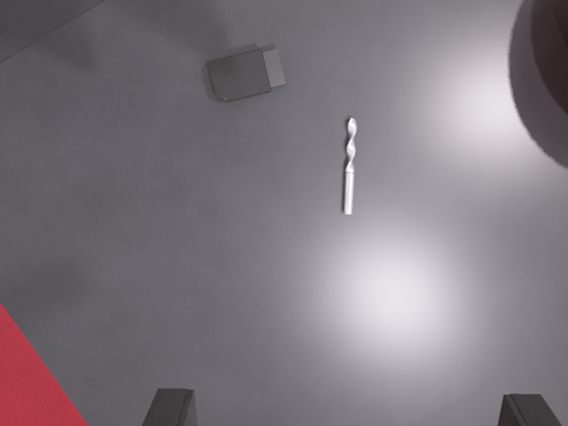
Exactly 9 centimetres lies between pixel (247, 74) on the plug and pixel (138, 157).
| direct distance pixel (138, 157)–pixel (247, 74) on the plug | 9 centimetres |
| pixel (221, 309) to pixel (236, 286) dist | 2 centimetres |
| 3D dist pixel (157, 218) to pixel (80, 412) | 16 centimetres |
